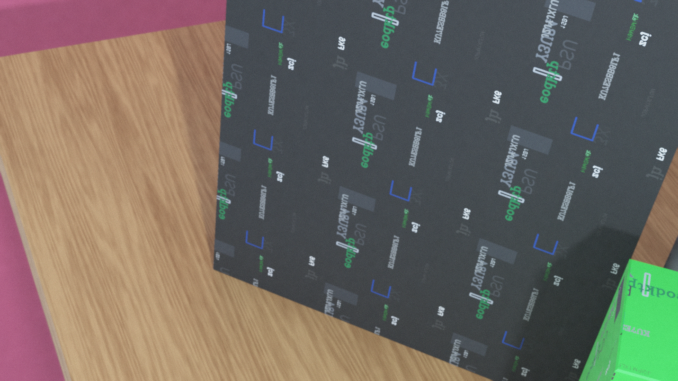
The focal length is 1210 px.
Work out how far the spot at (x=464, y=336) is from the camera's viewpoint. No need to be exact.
About 66 centimeters.
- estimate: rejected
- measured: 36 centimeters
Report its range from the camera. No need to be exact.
It's 36 centimeters away.
